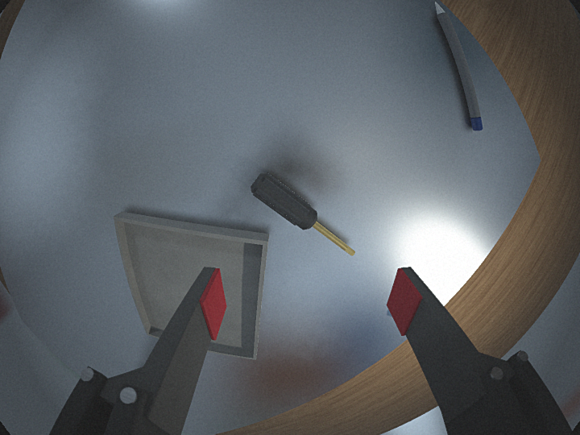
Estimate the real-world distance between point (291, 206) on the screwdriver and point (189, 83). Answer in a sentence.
The distance is about 12.9 cm.
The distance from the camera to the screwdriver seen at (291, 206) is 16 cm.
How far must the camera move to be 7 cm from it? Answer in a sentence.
Going by the figure you gave, it's 9 cm.
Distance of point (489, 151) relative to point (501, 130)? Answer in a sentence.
I get 3.4 cm.
